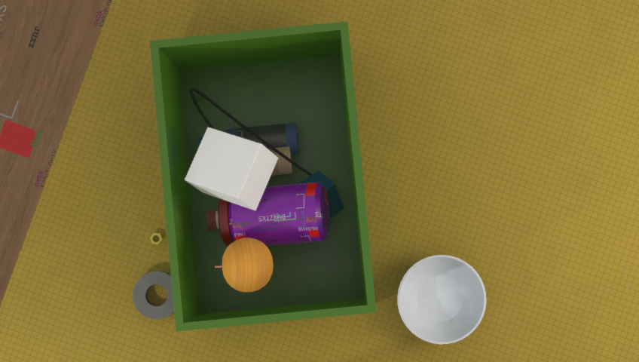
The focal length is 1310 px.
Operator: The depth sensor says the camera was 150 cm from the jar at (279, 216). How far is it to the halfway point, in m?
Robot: 0.75 metres
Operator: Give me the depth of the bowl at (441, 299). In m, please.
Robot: 1.66 metres
